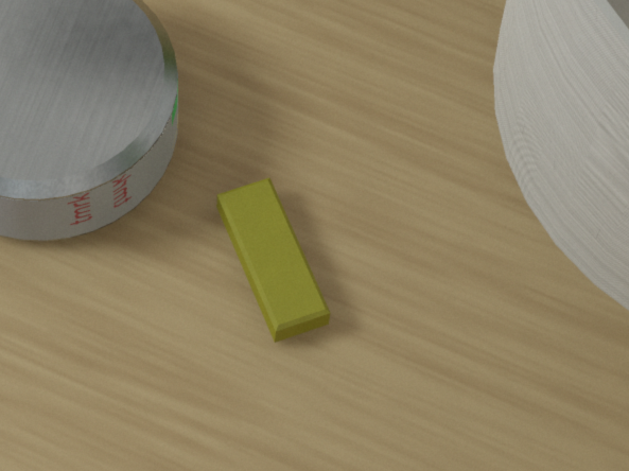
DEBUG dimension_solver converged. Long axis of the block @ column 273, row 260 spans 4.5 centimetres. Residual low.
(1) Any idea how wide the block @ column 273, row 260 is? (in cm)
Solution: 1.7 centimetres
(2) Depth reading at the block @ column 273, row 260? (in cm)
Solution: 49.7 centimetres
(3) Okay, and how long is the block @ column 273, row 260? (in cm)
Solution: 4.5 centimetres
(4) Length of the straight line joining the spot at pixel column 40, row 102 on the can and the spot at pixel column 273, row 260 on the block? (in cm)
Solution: 7.7 centimetres
